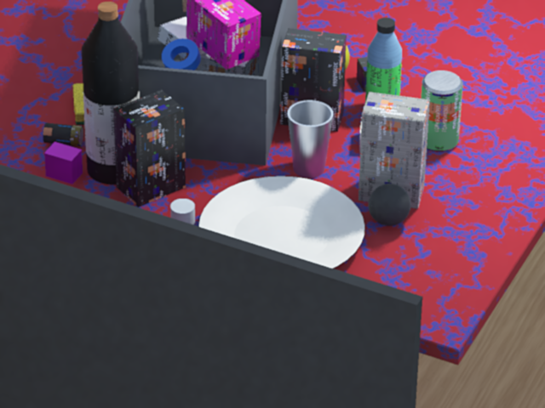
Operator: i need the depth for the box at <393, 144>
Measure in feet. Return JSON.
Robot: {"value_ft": 11.9}
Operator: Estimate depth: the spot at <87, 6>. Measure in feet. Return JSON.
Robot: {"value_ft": 13.6}
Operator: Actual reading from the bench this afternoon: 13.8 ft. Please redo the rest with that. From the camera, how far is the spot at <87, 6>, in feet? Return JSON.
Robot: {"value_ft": 13.8}
